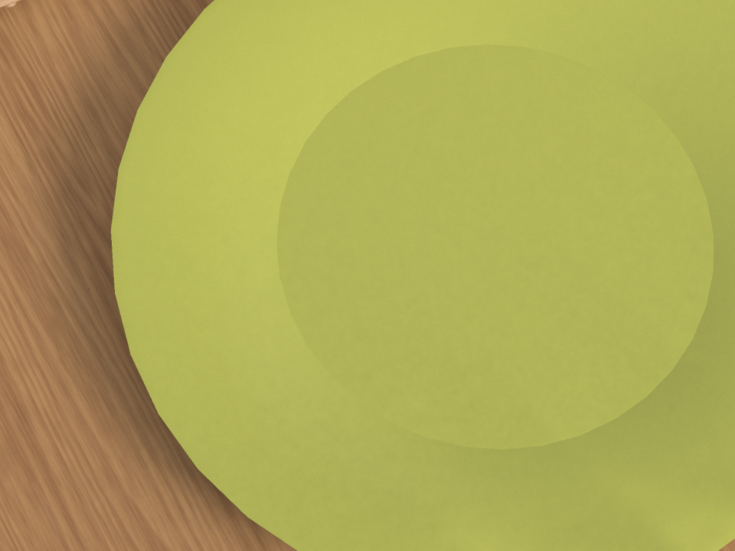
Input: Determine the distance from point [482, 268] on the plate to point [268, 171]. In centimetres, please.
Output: 7.5 cm
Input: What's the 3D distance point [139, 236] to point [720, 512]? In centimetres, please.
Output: 19.5 cm
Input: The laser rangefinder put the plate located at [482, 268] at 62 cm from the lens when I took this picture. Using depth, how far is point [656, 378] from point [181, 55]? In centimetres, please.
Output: 18 cm
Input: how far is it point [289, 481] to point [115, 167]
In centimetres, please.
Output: 12.2 cm
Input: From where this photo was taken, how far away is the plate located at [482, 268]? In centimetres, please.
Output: 62 cm
